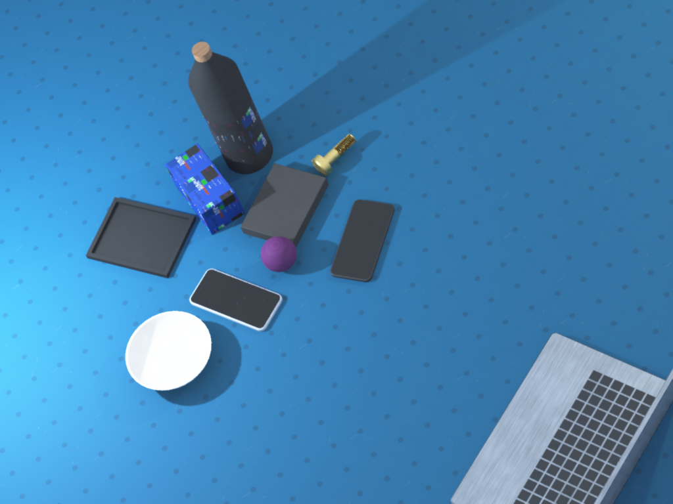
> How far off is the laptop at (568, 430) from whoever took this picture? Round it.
About 313 cm.
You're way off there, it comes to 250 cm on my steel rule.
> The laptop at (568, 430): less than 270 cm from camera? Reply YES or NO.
YES.
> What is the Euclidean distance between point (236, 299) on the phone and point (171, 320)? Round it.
About 9 cm.
